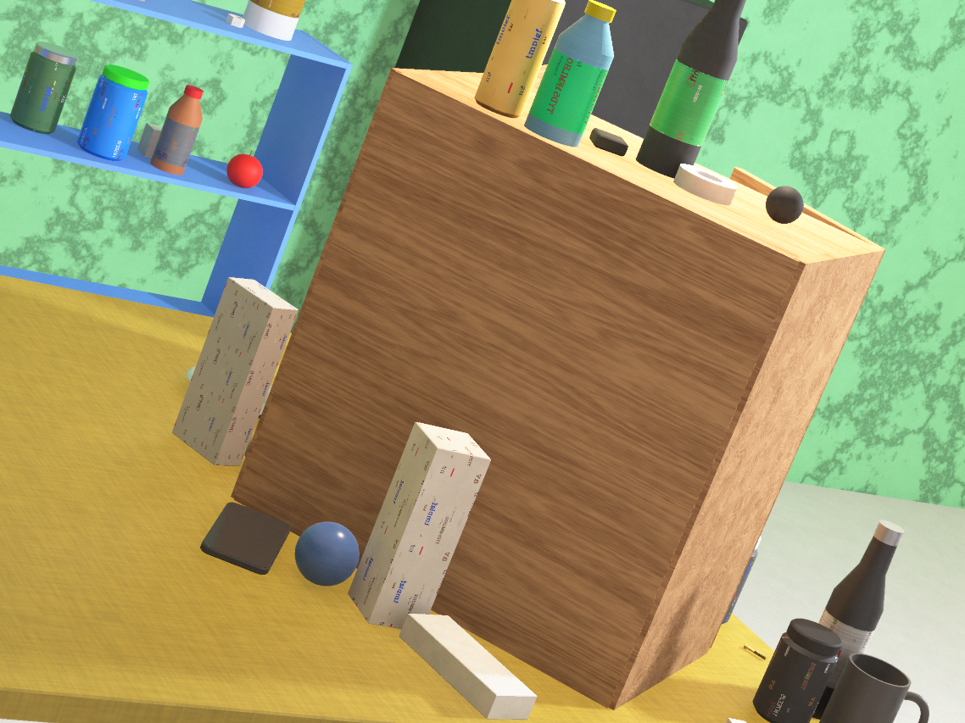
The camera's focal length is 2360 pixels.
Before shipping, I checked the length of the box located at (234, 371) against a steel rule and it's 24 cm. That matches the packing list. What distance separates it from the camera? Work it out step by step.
Actual size = 24.0 cm (given)
Edges: (202, 456), (265, 287)
Size in the image = sqrt((265 - 202)^2 + (456 - 287)^2) = 180 px
Depth = focal length * actual size / size in the image = 2360 * 24.0 / 180 = 314.7 cm
